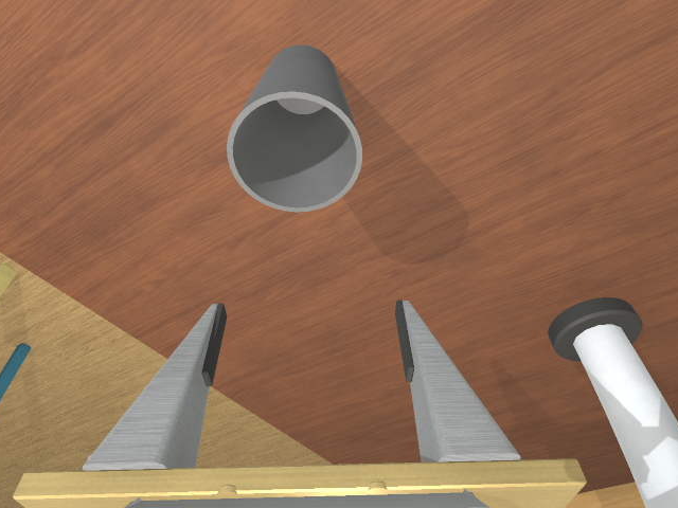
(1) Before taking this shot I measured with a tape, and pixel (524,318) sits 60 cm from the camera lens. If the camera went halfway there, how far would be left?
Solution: Going by the figure you gave, it's 30 cm.
